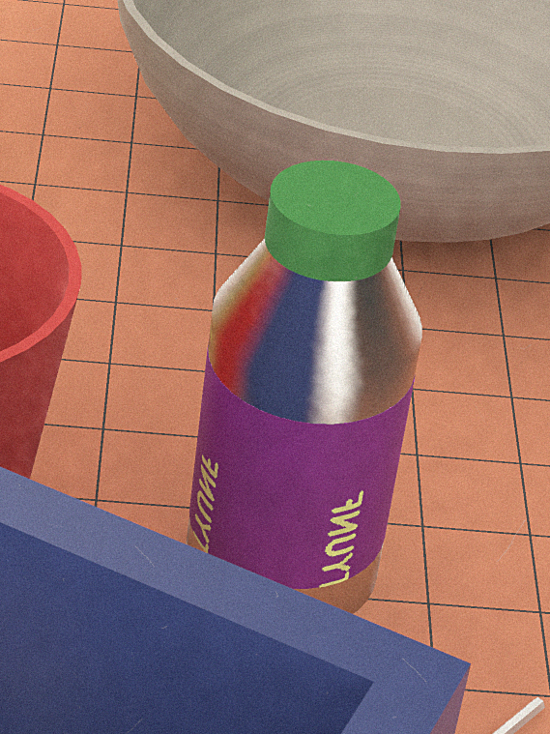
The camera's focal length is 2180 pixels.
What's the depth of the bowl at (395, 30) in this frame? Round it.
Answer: 30 inches
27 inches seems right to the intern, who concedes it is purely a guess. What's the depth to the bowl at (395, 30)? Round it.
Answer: 30 inches
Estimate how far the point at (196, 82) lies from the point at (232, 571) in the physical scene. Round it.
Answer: 10 inches
